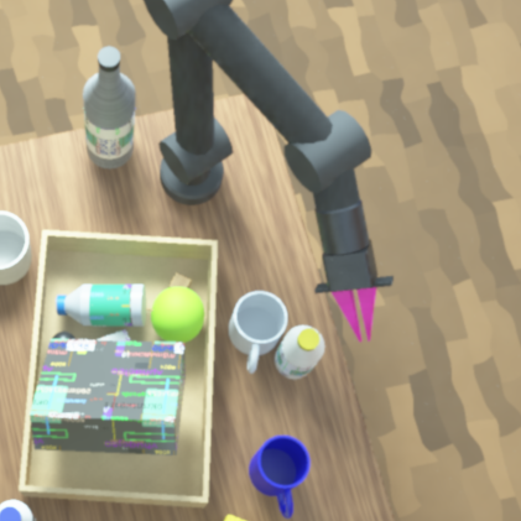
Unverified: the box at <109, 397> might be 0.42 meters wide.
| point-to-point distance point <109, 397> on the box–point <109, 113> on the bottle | 0.4 meters |
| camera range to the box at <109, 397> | 1.47 meters |
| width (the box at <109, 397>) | 0.2 meters |
